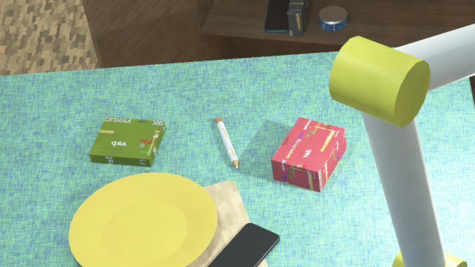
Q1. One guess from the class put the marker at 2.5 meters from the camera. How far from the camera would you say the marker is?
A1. about 2.27 meters

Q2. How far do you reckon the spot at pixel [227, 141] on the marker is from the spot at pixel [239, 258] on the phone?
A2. about 0.3 meters

